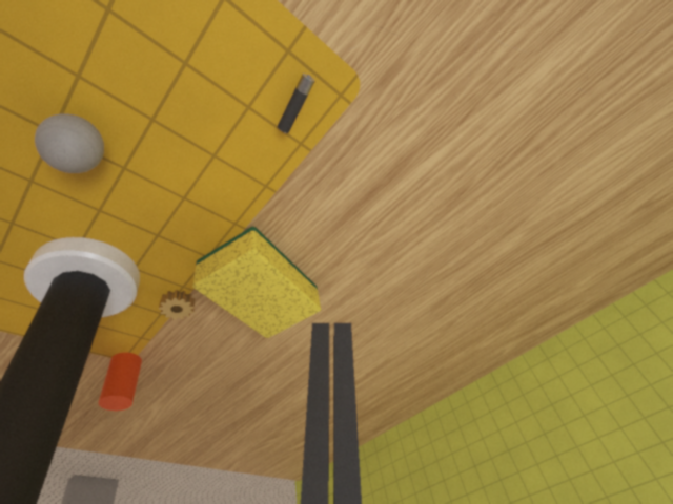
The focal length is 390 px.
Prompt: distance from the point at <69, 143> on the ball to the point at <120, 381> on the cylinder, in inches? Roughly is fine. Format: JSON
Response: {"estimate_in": 11}

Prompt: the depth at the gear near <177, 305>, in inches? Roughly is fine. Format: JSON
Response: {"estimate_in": 16}

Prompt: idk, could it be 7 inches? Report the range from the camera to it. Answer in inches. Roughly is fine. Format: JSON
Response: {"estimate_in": 16}

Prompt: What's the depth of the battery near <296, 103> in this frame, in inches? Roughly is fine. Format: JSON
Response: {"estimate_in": 11}

